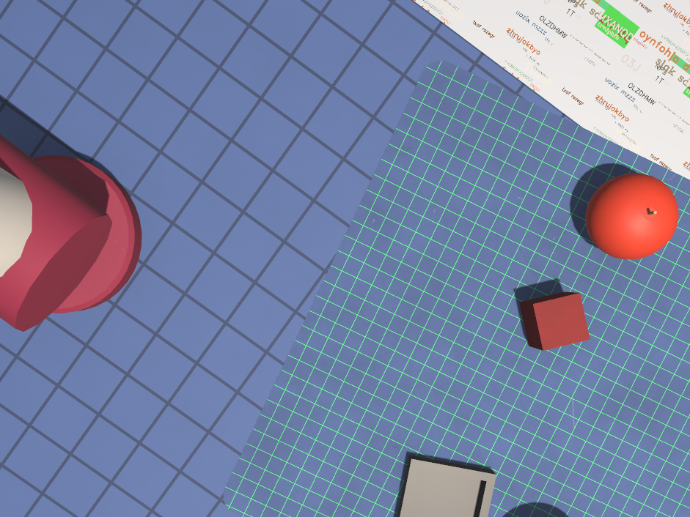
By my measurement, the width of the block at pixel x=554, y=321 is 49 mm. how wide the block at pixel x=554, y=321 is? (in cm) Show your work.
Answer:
Physical size = 4.9 cm (your figure)
So the width is 4.9 cm.
